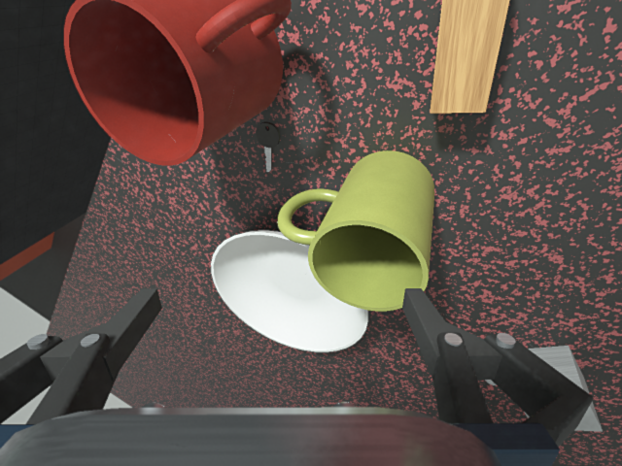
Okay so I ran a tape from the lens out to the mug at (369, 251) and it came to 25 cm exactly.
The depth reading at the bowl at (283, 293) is 38.7 cm.
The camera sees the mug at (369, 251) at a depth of 25 cm.
